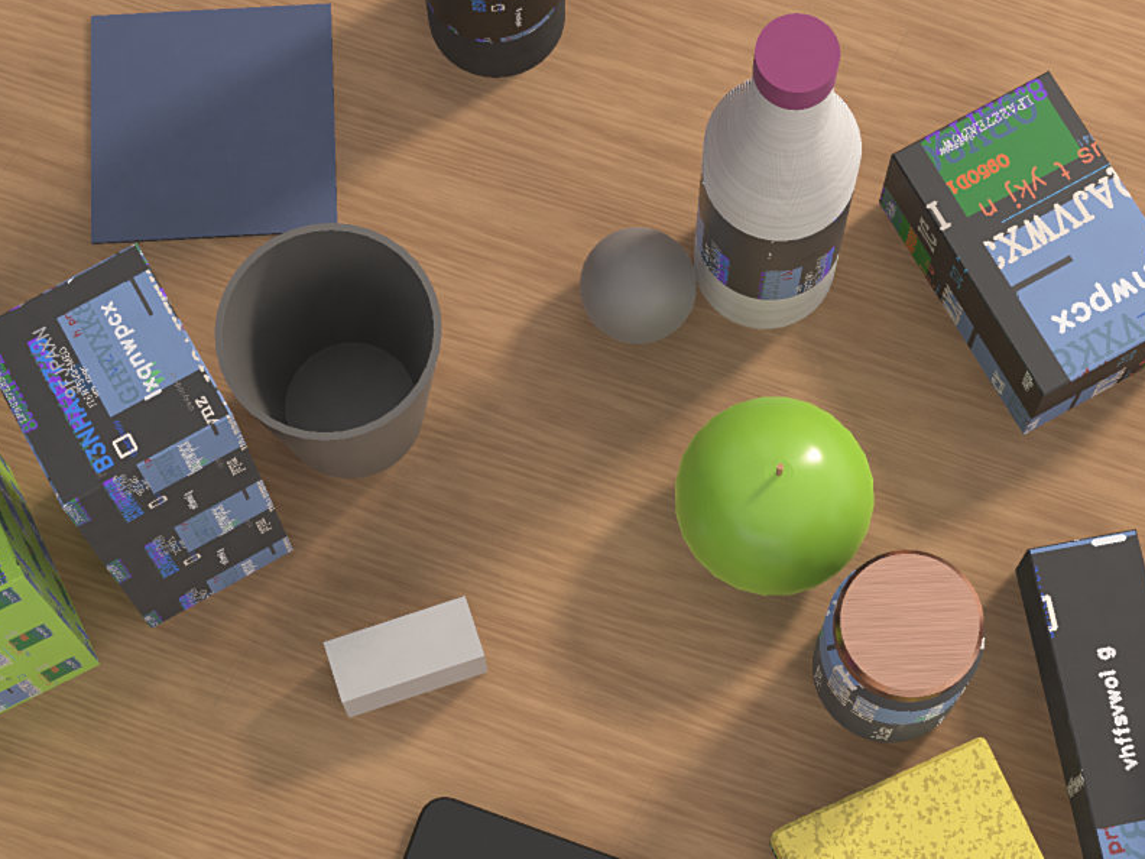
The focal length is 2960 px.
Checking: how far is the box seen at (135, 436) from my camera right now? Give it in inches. It's about 40.2 inches away.
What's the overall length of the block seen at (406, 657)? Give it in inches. Around 2.3 inches long.
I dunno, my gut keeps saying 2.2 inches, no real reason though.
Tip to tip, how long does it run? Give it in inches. Roughly 2.3 inches at its longest.
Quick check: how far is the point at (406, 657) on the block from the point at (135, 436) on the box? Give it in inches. Just about 7.8 inches.
